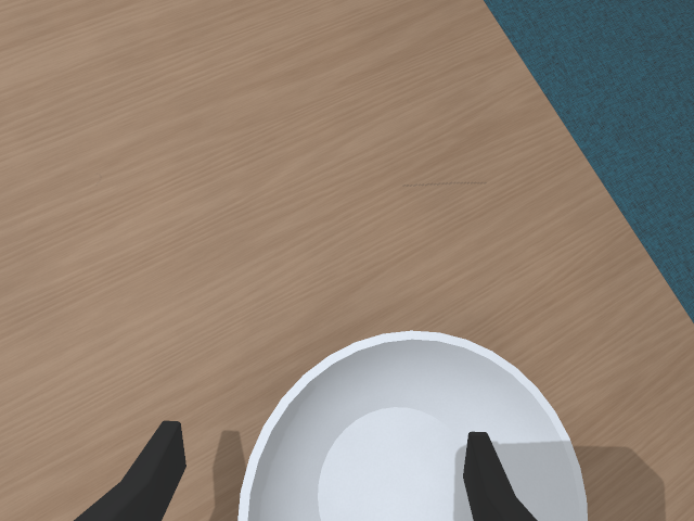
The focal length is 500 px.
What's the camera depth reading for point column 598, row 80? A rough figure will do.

138 centimeters

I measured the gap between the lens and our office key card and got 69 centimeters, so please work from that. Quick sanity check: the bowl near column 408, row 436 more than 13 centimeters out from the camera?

yes

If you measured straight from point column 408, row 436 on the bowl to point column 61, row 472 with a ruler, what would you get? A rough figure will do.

13 centimeters

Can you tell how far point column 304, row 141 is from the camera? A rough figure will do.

22 centimeters

